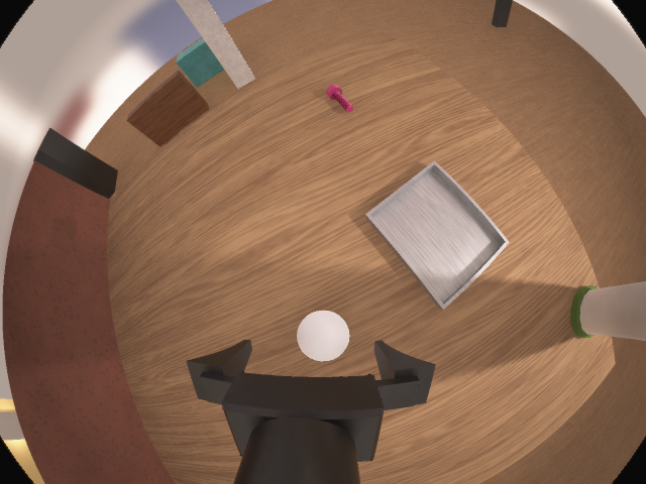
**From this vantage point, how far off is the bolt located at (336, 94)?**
15.7 inches.

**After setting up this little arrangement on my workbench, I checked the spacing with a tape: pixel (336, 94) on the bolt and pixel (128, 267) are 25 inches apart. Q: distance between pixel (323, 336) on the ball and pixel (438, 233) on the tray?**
8.4 inches.

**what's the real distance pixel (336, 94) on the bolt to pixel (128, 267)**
25 inches.

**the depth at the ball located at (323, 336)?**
9.9 inches.

